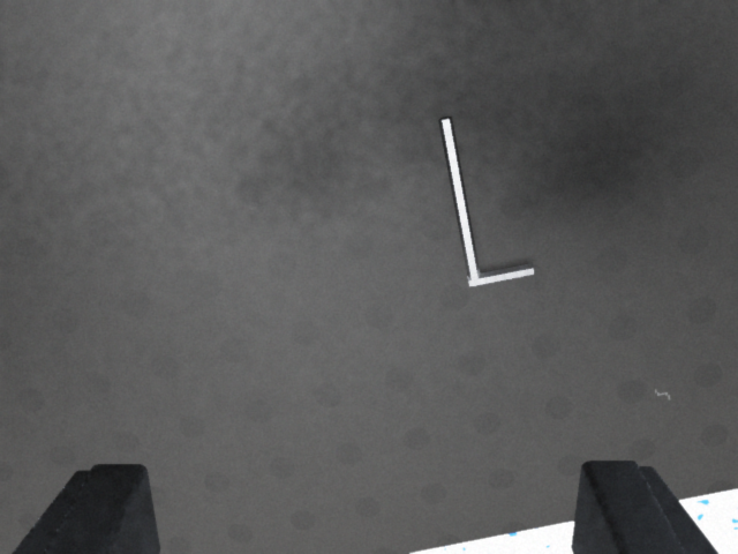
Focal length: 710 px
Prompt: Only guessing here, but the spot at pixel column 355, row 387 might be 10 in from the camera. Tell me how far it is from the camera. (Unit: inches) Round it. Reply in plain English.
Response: The camera is 9 in from the spot at pixel column 355, row 387.

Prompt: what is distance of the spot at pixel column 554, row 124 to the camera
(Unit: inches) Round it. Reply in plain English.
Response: It's about 8 in away.

